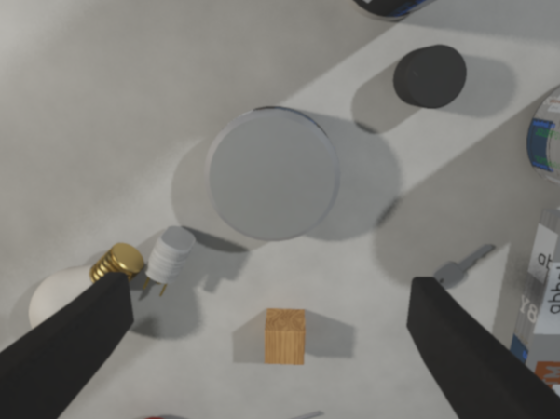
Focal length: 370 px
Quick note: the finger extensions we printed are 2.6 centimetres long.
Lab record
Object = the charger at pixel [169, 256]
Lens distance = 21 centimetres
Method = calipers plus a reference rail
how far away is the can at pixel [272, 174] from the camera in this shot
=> 19.2 centimetres
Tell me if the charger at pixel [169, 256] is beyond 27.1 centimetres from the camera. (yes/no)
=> No
